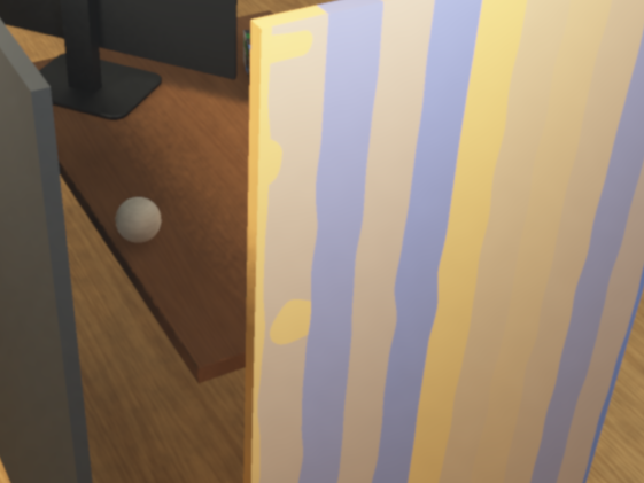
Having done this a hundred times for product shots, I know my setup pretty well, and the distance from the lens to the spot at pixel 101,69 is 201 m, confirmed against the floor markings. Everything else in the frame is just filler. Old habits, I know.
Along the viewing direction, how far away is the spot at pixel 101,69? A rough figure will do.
About 201 cm, going by the photo. Is 201 m a typo?
